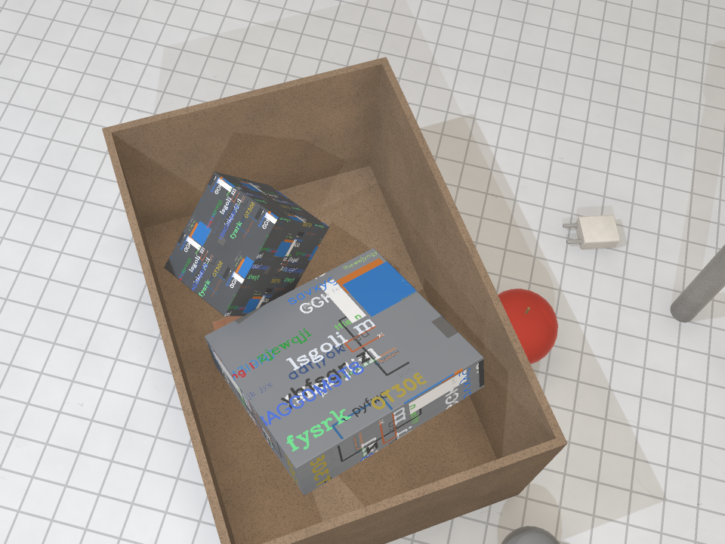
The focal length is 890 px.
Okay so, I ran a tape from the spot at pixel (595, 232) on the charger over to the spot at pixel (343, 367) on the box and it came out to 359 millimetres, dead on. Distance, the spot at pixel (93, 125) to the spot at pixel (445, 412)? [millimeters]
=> 486 millimetres.
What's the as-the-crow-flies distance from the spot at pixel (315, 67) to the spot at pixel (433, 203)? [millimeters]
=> 314 millimetres.
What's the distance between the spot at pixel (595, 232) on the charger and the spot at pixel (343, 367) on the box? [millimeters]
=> 359 millimetres.
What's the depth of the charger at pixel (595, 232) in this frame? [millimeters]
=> 917 millimetres.
